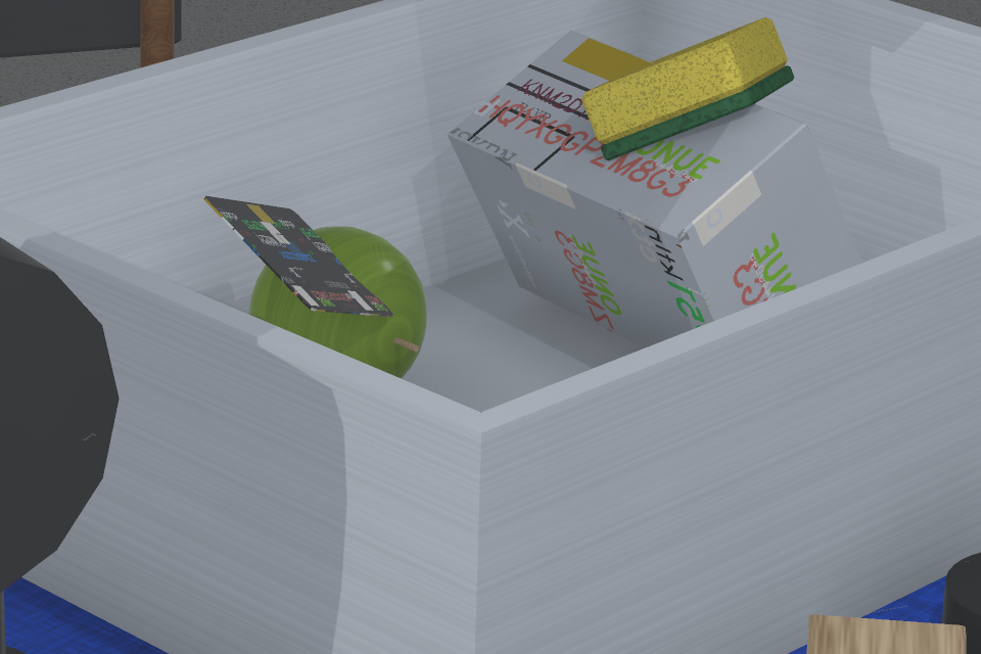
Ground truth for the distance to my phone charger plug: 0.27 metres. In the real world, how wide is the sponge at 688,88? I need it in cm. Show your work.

Distance from the camera ≈ 131.9 cm
Edge pixels: (674, 53), (702, 124)
Size in the image = √((702 − 674)² + (124 − 53)²) = 76 px
Focal length ≈ 3720 px
Physical size = distance from the camera × size in the image / focal length = 131.9 × 76 / 3720 = 2.7 cm
